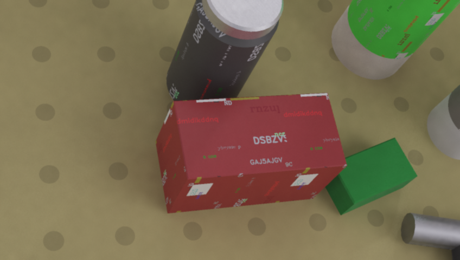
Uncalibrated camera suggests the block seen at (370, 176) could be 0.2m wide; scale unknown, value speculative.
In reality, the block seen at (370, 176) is 0.04m wide.
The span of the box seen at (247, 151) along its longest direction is 0.15m.
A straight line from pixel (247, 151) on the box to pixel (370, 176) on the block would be 0.13m long.
